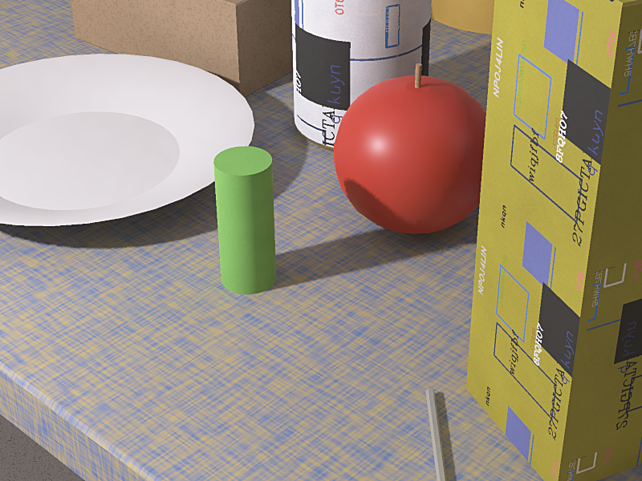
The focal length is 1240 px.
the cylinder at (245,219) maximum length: 6.1 centimetres
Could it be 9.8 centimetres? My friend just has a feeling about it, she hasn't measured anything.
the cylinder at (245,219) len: 6.1 centimetres
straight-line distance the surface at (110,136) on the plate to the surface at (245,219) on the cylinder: 15 centimetres
